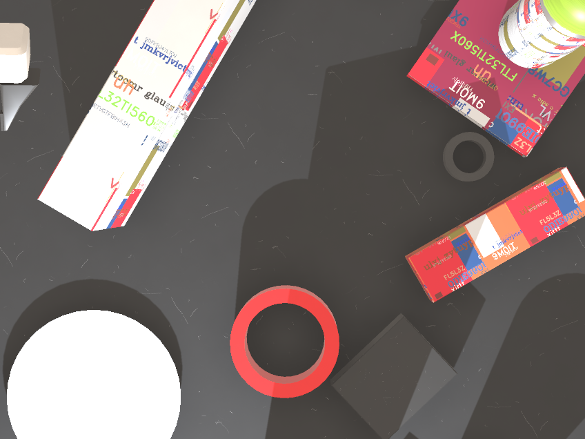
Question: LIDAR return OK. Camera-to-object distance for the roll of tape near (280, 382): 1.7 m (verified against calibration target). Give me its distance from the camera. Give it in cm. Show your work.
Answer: Distance from the camera ≈ 170.0 cm (given)
Answer: 170.0 cm
